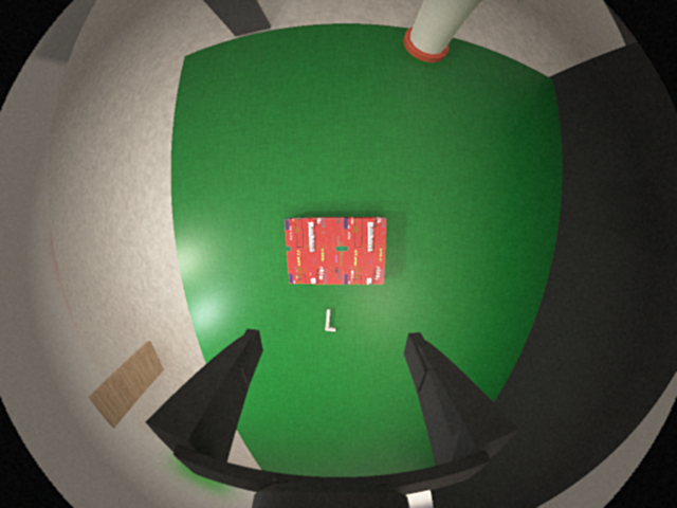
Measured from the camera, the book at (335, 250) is 40 cm away.
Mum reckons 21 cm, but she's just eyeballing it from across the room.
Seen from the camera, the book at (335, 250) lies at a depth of 40 cm.
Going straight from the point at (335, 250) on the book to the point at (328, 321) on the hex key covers 15.7 cm.
